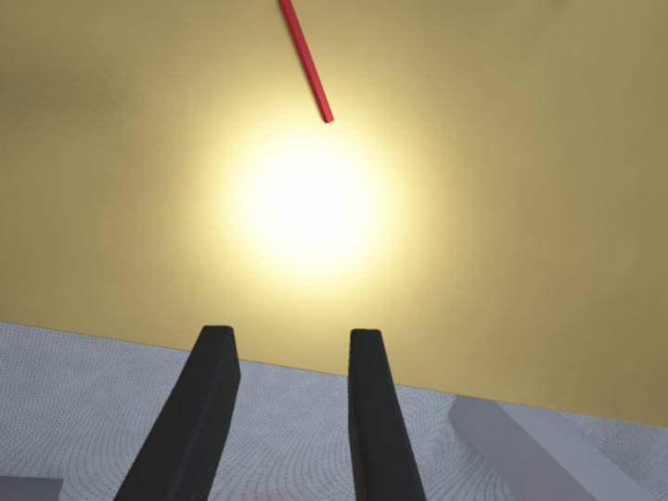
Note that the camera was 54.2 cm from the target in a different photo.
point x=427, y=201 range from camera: 36 cm
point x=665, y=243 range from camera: 46.5 cm
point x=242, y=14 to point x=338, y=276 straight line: 19 cm
